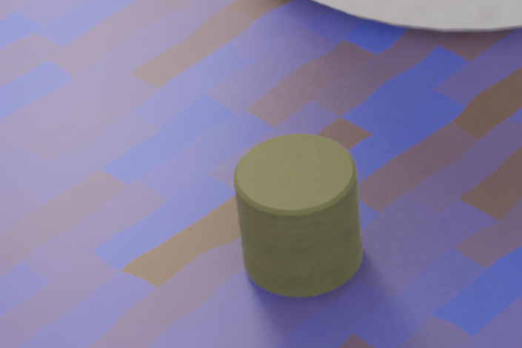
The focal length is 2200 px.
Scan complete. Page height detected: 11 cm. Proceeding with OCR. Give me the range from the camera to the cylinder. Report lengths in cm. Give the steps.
Real size ~ 2.7 cm
Edge pixels: (238, 219), (359, 210)
Size in the image = sqrt((359 - 238)**2 + (219 - 210)**2) = 121 px
Distance = focal length * real size / size in the image = 2200 * 2.7 / 121 = 49.1 cm
